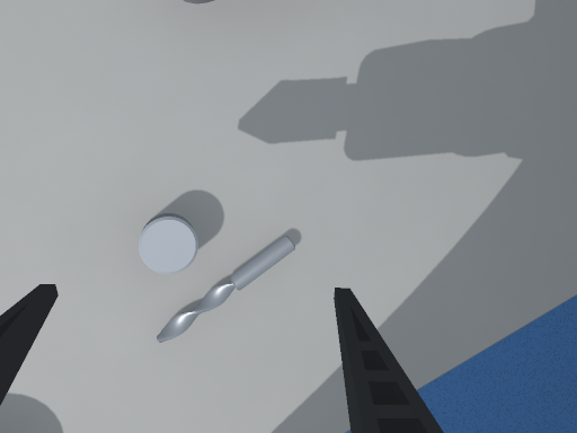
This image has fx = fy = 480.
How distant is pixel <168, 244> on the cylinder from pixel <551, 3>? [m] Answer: A string stretched from pixel <168, 244> on the cylinder to pixel <551, 3> would measure 0.281 metres.
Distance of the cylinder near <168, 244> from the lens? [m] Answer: The camera is separated from the cylinder near <168, 244> by 0.236 metres.
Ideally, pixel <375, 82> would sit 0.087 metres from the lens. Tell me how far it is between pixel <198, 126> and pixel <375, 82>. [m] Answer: Between pixel <198, 126> and pixel <375, 82>, the distance is 0.107 metres.
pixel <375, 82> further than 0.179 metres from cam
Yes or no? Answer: Yes.
